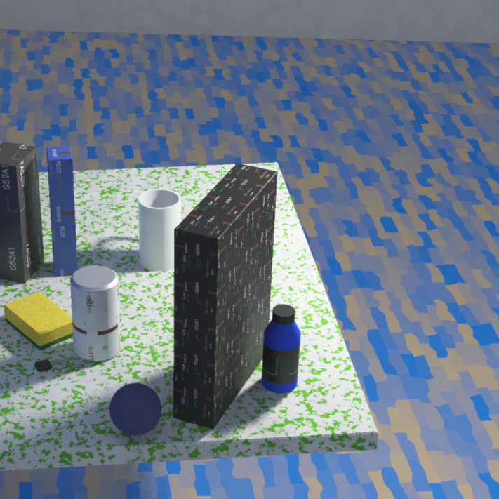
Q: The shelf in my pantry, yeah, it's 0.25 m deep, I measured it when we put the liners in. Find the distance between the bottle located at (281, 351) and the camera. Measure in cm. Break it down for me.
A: True size ≈ 4.7 cm
Opposite edges: (263, 347), (299, 349)
Size in the image = √((299 − 263)² + (349 − 347)²) = 36 px
Focal length ≈ 1200 px
Depth = focal length × true size / size in the image = 1200 × 4.7 / 36 = 156.7 cm
